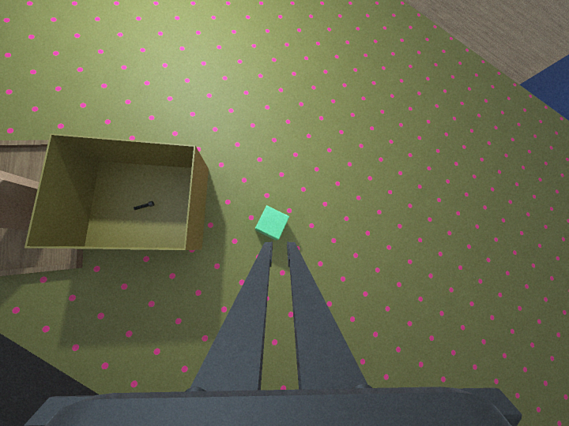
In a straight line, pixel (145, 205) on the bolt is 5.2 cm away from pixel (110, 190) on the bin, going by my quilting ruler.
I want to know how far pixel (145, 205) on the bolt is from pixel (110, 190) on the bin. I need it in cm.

5.2 cm

